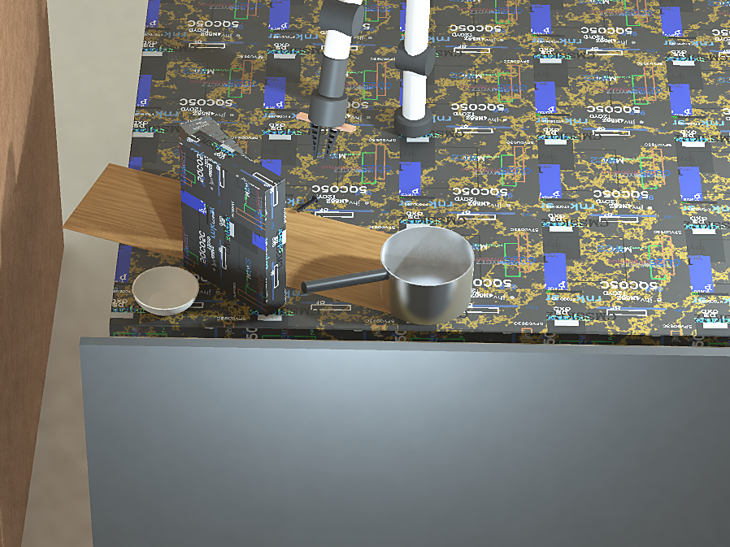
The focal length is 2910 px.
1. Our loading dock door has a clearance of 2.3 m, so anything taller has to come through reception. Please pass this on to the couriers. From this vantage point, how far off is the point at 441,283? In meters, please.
around 5.35 m
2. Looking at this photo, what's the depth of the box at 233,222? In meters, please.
around 5.2 m
